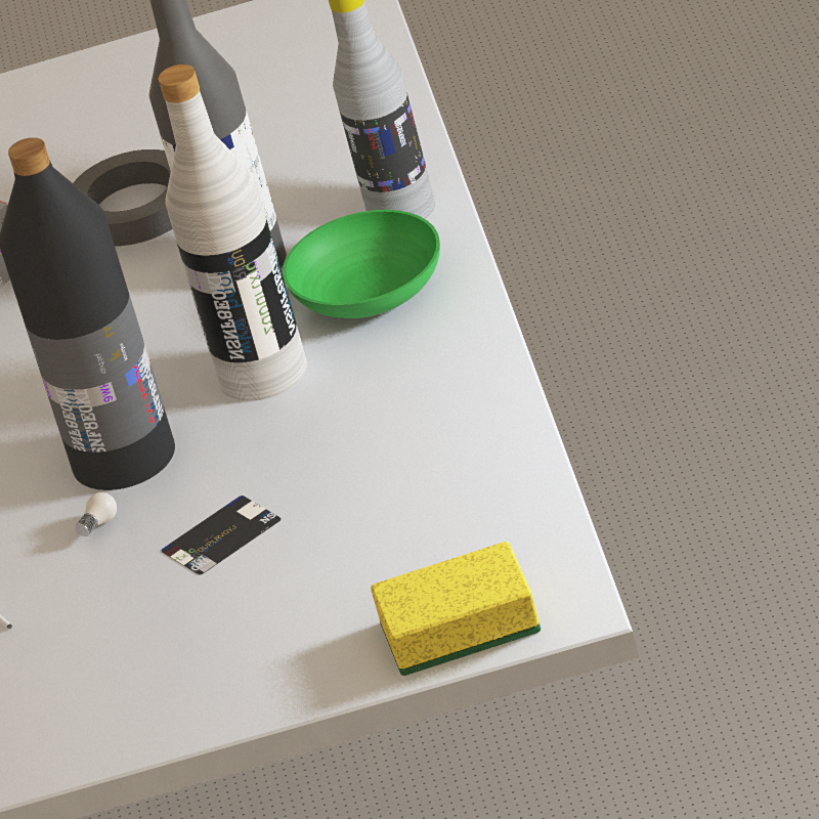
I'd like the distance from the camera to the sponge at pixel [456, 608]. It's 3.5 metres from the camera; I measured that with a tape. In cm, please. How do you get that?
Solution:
Depth = 350.0 cm, as given
No estimate is needed, so the answer is 350.0 cm.
